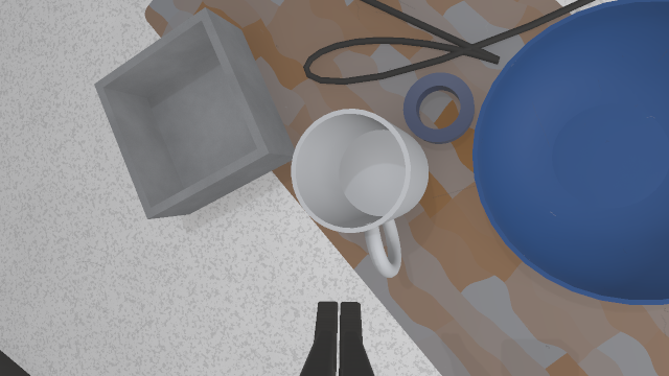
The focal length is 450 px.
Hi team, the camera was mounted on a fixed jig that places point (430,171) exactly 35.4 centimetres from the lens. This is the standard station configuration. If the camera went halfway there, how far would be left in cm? 17.7 centimetres.
